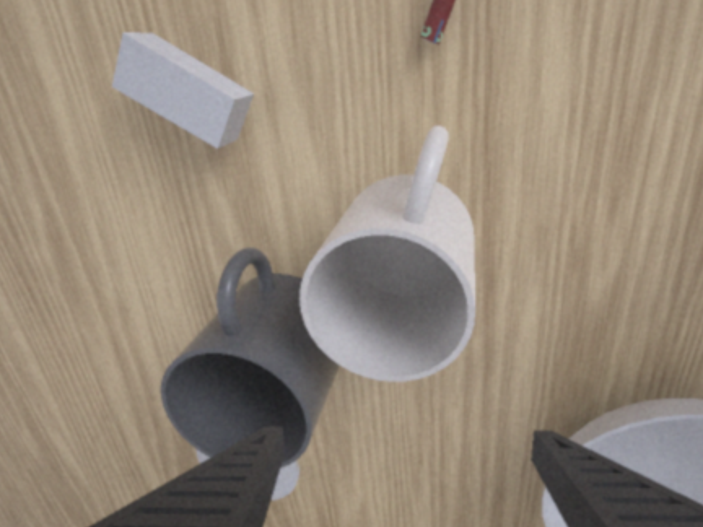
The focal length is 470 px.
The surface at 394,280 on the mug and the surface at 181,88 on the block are 16.2 cm apart.
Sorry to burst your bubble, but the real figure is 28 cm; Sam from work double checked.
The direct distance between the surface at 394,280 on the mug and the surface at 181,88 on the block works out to 28 cm.
